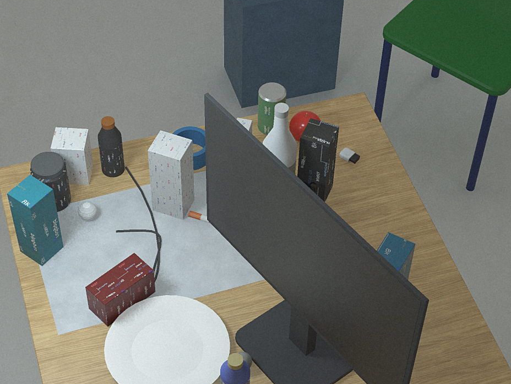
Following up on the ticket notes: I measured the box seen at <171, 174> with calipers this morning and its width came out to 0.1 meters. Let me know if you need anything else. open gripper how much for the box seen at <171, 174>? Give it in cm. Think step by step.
True span = 10.0 cm (given)
Answer: 10.0 cm
